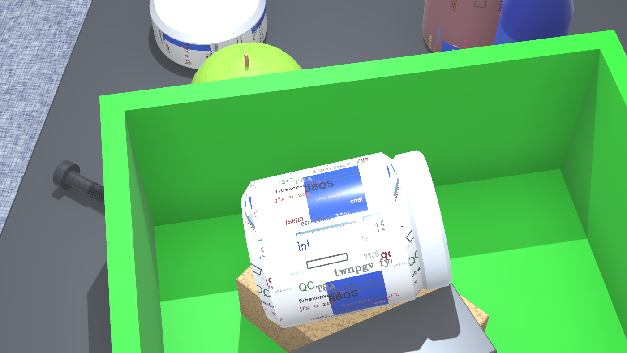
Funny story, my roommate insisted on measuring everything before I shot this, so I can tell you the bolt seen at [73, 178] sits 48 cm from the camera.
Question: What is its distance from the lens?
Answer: 48 cm from the camera.

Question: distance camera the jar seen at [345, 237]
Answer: The camera is 34.6 cm from the jar seen at [345, 237].

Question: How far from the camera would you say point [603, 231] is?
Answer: It's 44.5 cm away.

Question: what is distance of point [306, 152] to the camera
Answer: That's 44.5 cm.

